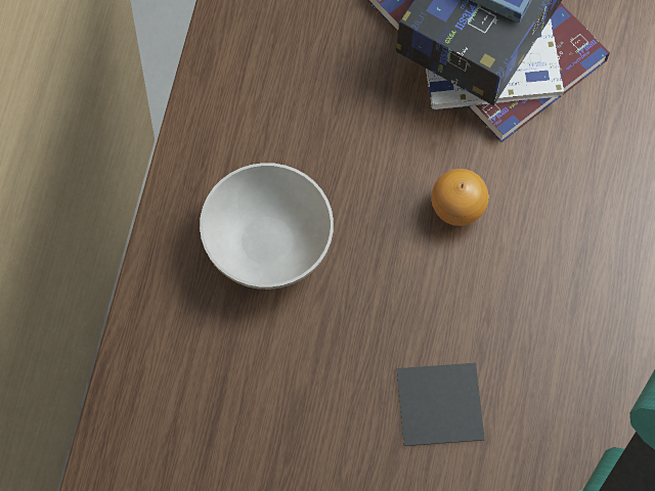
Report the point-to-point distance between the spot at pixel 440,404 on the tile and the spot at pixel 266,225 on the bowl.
Roughly 0.3 metres

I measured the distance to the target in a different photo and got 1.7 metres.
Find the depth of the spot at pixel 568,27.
Roughly 2 metres

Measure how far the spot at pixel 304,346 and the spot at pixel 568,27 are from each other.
Roughly 0.5 metres

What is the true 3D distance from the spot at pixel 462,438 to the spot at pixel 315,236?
Roughly 0.3 metres

